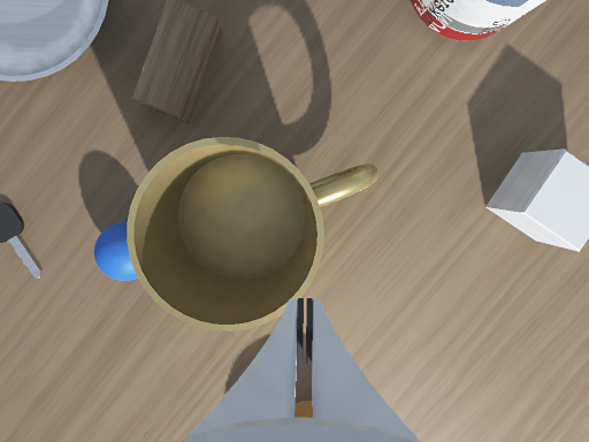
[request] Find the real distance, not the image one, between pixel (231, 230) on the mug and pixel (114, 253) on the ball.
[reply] 6.8 centimetres
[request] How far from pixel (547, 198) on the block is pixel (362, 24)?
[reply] 14.6 centimetres
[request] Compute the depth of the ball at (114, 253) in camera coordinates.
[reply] 22.5 centimetres
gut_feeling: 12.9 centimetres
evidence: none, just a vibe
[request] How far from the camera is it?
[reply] 22.5 centimetres
